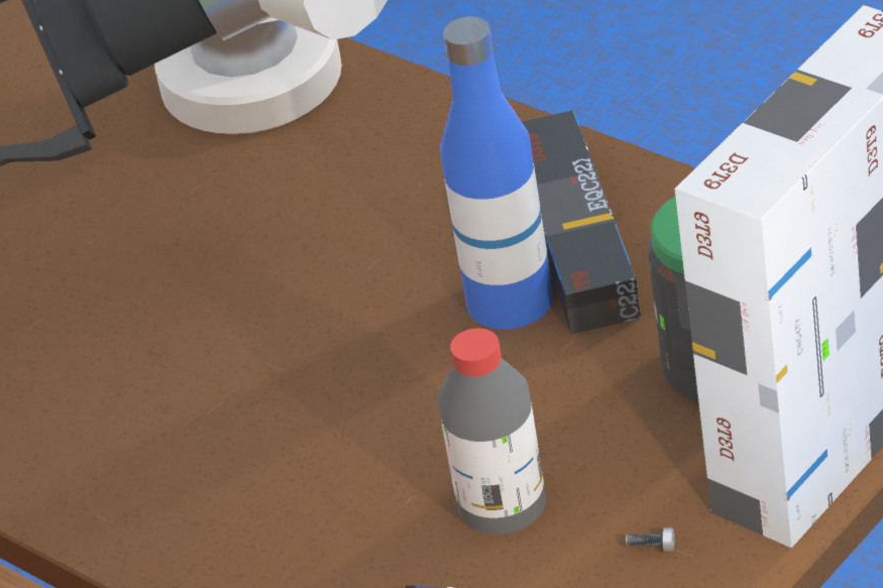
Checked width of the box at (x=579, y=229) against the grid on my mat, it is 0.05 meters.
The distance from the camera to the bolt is 2.07 meters.
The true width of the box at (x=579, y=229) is 0.05 meters.
